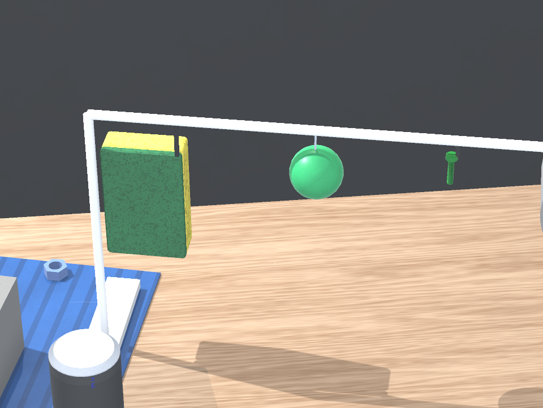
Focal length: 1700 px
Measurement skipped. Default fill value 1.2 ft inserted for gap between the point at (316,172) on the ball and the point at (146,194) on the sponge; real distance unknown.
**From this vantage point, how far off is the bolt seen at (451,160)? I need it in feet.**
4.3 ft.

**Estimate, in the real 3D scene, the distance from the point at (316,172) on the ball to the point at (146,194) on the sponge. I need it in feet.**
0.5 ft.

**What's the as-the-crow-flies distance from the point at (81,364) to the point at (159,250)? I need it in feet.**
0.6 ft.

